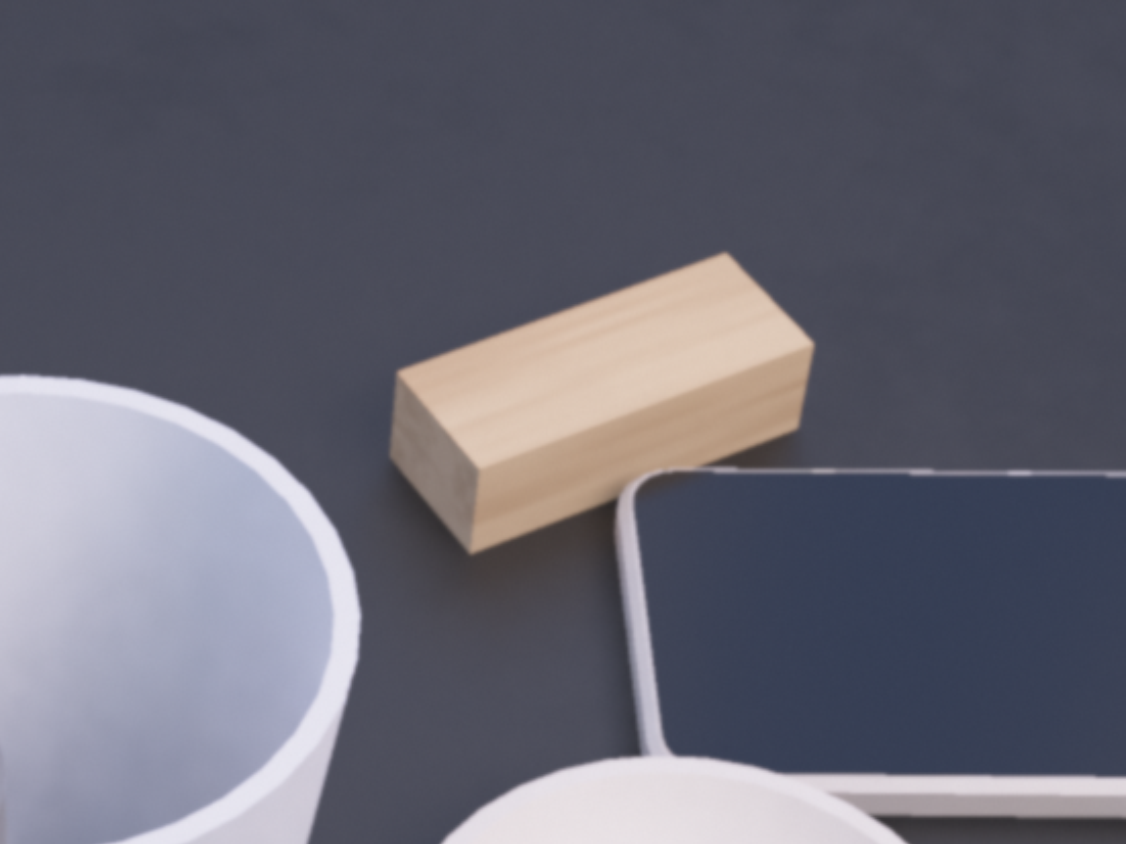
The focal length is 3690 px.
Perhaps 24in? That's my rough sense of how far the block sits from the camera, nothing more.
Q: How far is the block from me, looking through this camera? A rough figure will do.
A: 23in
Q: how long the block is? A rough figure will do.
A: 3in
